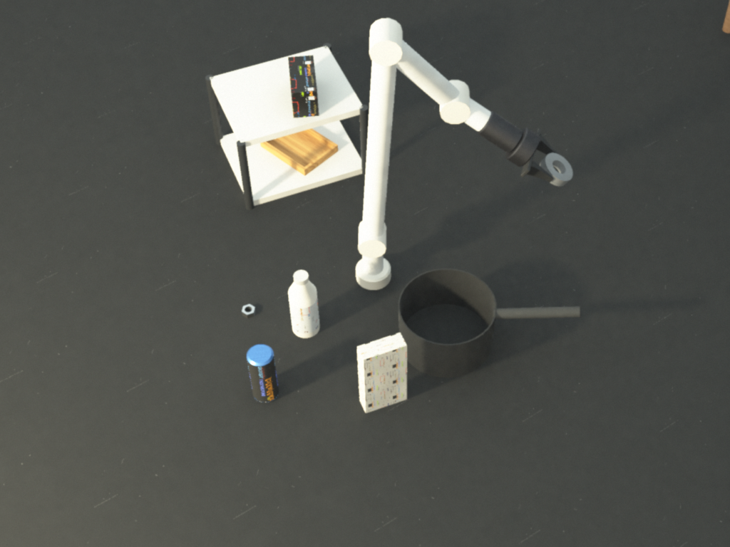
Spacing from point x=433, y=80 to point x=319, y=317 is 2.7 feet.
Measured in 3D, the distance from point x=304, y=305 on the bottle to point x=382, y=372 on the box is 1.1 feet.
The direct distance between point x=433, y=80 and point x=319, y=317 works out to 2.7 feet.
